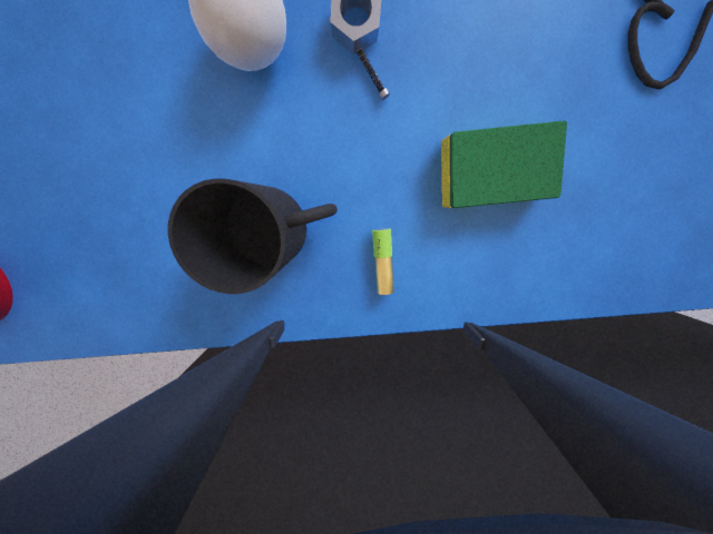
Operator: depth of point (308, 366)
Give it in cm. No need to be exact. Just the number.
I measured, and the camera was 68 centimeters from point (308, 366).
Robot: 68
